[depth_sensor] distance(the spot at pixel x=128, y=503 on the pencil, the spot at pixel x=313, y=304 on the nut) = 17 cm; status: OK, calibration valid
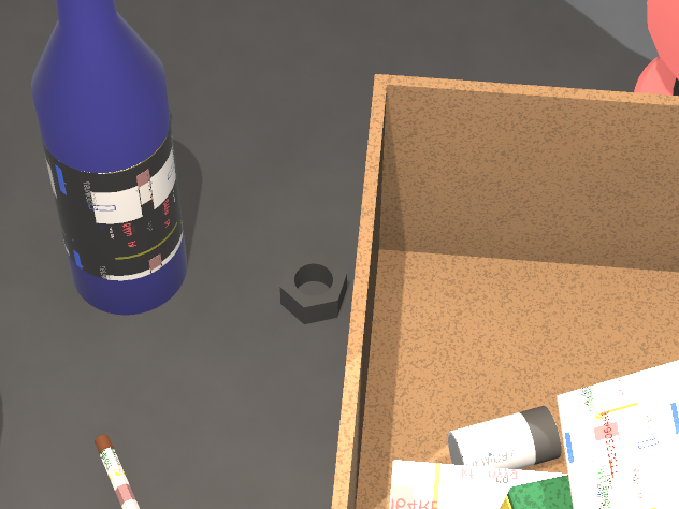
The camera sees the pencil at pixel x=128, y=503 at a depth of 98.6 cm.
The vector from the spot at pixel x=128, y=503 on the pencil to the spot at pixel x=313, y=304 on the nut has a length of 17 cm.
